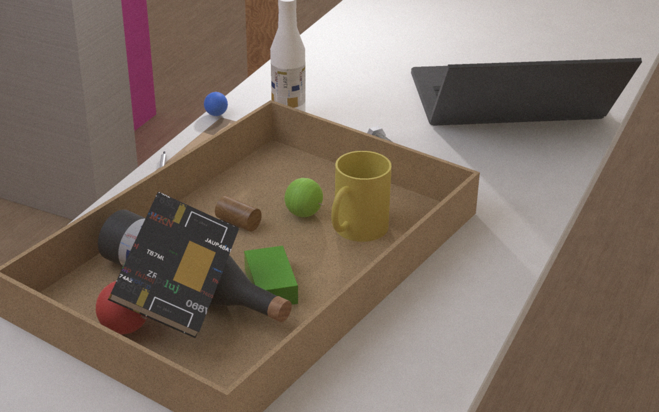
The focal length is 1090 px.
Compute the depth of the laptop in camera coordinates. About 1.83 m from the camera.
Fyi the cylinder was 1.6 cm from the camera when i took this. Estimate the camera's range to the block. I'd say 1.5 m.
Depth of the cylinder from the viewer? It looks closer to 1.62 m, so I'd double-check that 1.6 cm.
